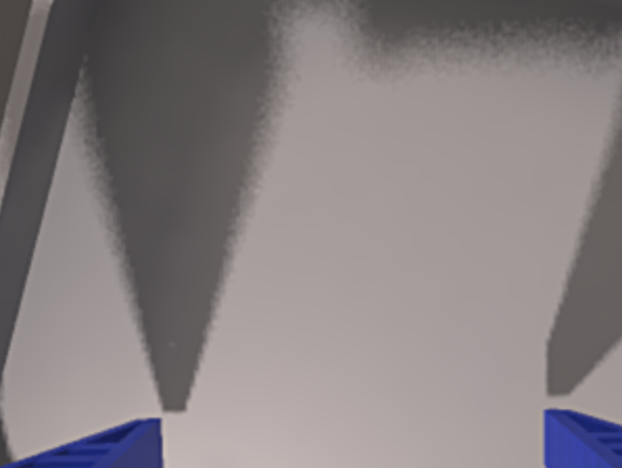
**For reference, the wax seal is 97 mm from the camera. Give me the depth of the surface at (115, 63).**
153 mm

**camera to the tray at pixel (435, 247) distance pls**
156 mm

